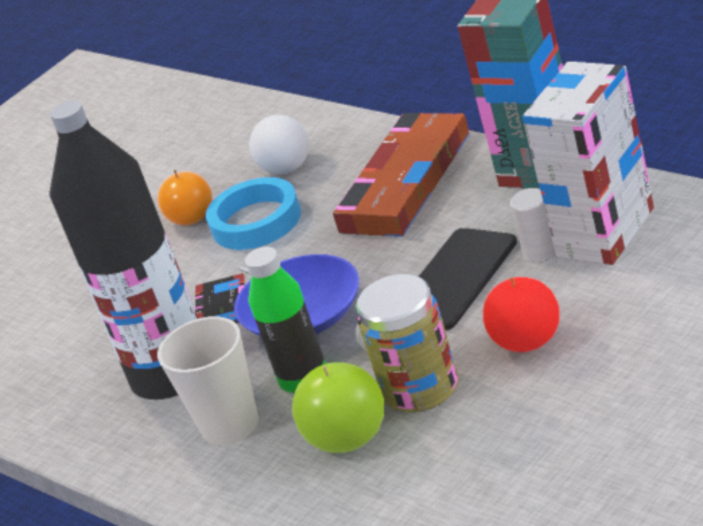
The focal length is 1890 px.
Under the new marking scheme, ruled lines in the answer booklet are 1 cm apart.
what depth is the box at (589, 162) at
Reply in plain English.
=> I'd estimate 176 cm.
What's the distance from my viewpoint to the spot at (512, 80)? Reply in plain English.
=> Roughly 189 cm.
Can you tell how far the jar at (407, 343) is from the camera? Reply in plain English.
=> Its depth is about 167 cm.
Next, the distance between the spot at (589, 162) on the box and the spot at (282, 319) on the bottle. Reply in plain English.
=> approx 32 cm
